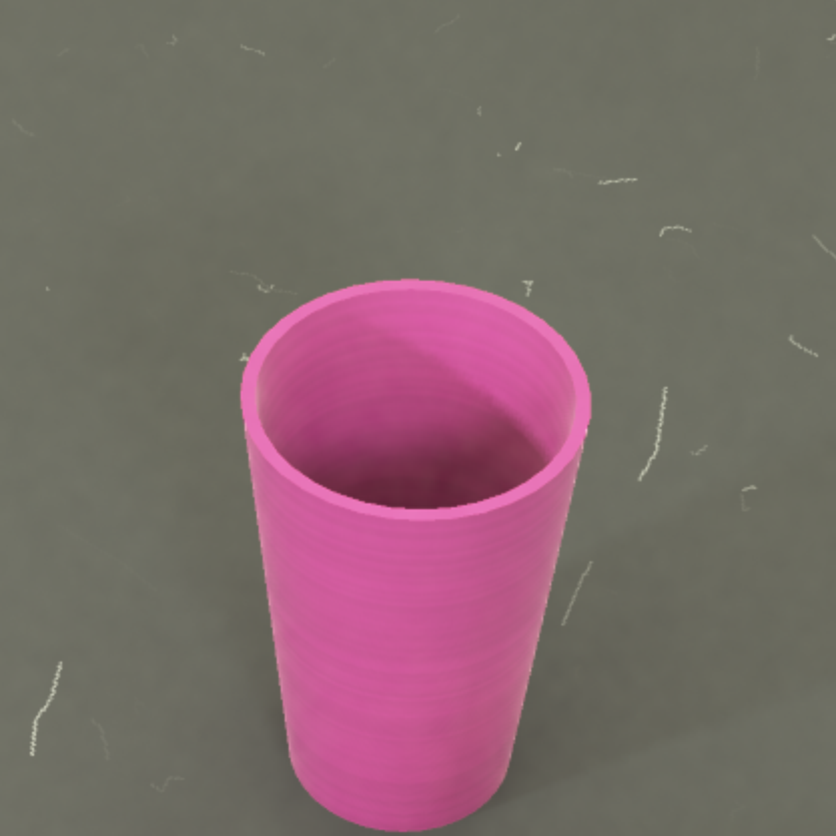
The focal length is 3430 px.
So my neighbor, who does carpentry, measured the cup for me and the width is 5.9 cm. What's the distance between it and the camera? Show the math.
Real span: about 5.9 cm (your figure)
Endpoints: (264, 574), (562, 533)
Span in the image = sqrt((562 - 264)^2 + (574 - 533)^2) = 301 px
Distance = focal length * real span / span in the image = 3430 * 5.9 / 301 = 67.2 cm
